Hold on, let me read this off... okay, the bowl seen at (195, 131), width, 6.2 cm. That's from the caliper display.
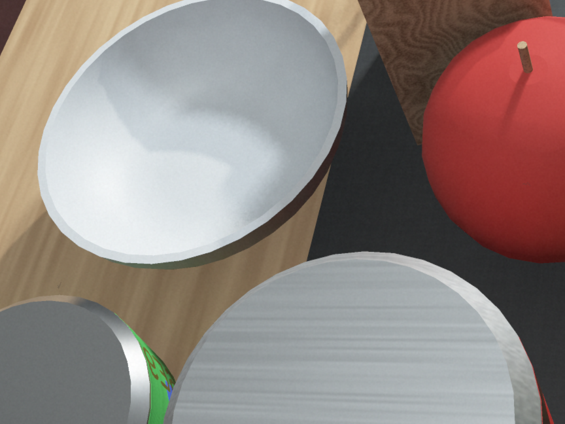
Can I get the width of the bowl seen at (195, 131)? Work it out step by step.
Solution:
True size = 6.2 cm (your figure)
Answer: 6.2 cm
